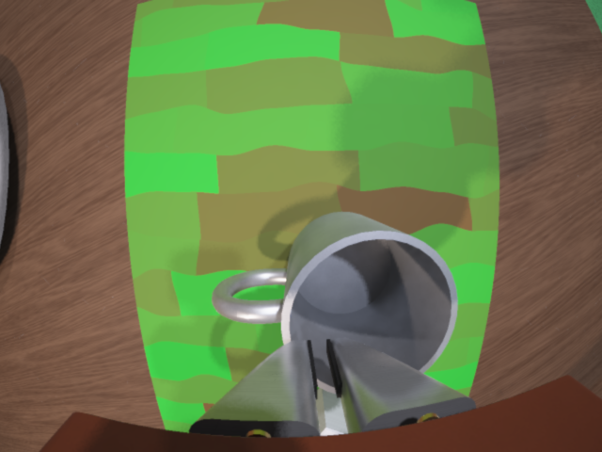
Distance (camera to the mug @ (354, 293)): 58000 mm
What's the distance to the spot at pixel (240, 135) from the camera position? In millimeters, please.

around 190 mm

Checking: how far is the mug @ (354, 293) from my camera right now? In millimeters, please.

I think there's been a mix-up: it looks like 200 mm, not 58000 mm.

